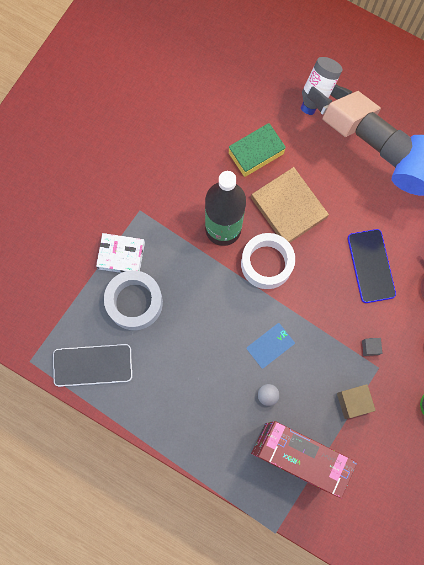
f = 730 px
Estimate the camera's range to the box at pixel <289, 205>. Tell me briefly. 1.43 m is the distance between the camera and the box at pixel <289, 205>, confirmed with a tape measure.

The box at pixel <289, 205> sits 1.43 m from the camera.

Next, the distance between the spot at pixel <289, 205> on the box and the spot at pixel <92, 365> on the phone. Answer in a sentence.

In the real scene, the spot at pixel <289, 205> on the box and the spot at pixel <92, 365> on the phone are separated by 0.49 m, point to point.

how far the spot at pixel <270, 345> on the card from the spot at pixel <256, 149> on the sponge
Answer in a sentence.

In the real scene, the spot at pixel <270, 345> on the card and the spot at pixel <256, 149> on the sponge are separated by 0.39 m, point to point.

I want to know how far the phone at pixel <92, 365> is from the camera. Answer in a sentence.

The camera is separated from the phone at pixel <92, 365> by 1.38 m.

